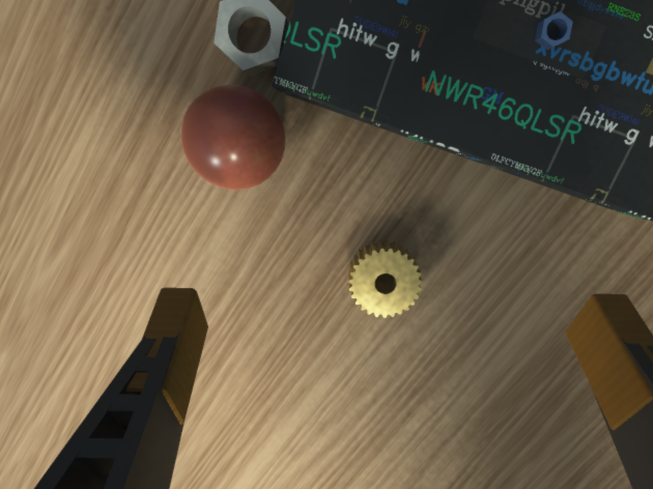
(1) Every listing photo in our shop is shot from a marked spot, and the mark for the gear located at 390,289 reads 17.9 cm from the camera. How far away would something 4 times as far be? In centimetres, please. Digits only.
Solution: 71.6
